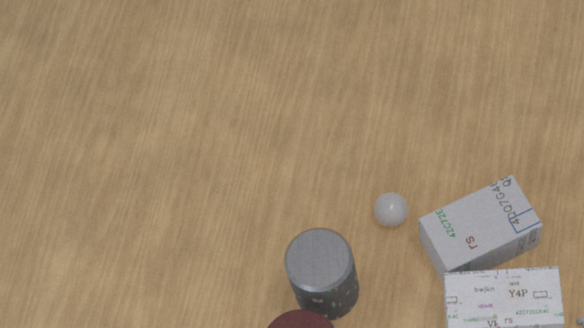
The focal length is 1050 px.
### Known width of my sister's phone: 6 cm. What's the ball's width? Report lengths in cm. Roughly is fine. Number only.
4

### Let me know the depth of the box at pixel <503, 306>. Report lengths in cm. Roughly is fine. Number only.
114

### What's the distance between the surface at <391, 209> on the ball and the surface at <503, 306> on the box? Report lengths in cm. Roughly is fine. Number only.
18

